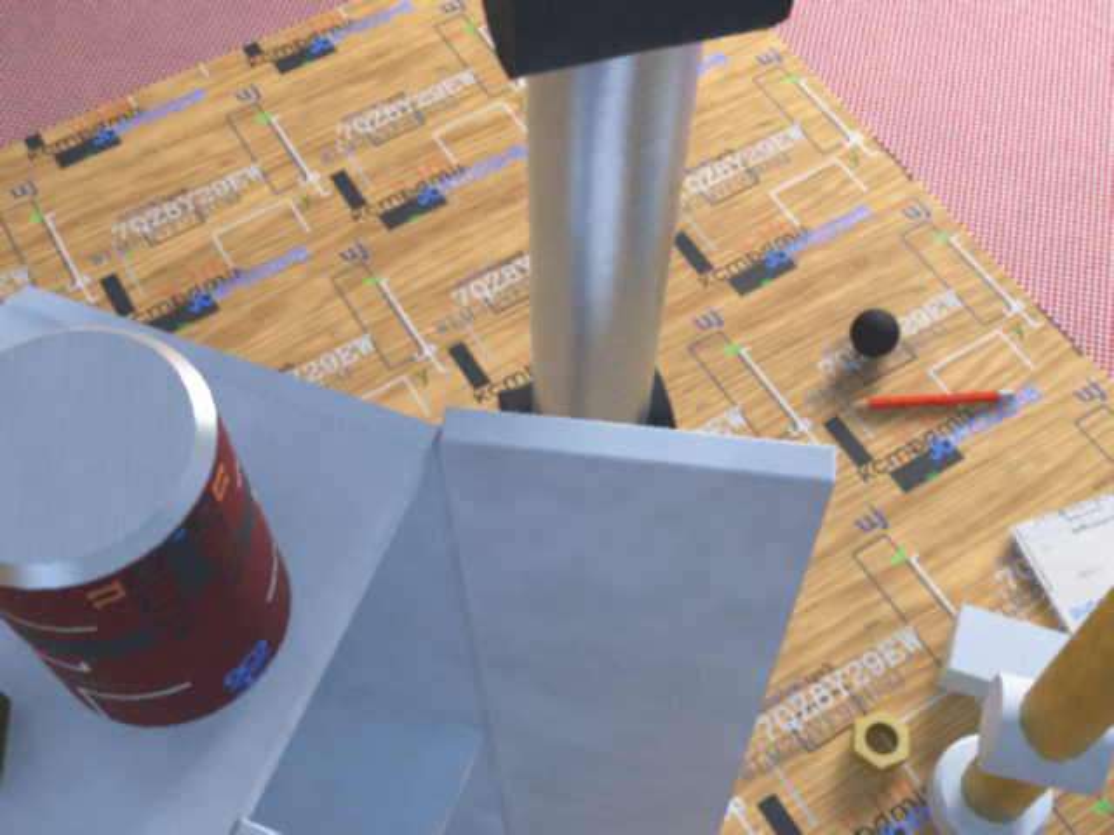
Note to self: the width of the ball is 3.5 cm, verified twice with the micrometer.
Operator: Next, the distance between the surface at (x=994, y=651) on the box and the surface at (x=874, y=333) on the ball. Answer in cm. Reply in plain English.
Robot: Measured in 3D, the distance from the surface at (x=994, y=651) on the box to the surface at (x=874, y=333) on the ball is 25.1 cm.
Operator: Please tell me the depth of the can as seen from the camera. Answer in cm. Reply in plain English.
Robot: The can has a depth from the camera of 28 cm.
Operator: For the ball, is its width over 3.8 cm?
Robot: no
